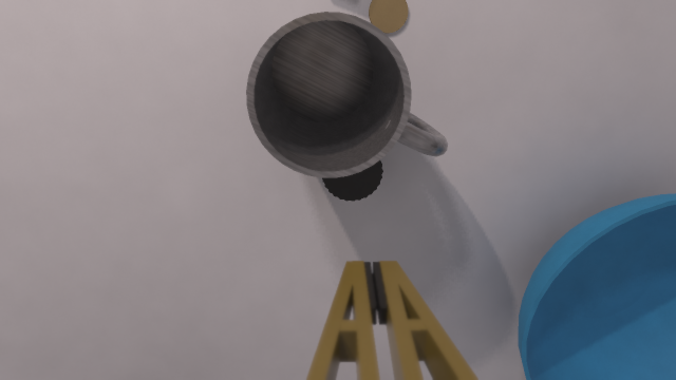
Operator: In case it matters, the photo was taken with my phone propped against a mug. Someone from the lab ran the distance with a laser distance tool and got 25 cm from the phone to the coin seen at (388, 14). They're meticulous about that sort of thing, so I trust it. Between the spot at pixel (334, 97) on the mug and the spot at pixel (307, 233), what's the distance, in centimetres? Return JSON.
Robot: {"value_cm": 9.7}
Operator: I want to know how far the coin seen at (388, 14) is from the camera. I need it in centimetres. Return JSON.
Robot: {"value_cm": 25}
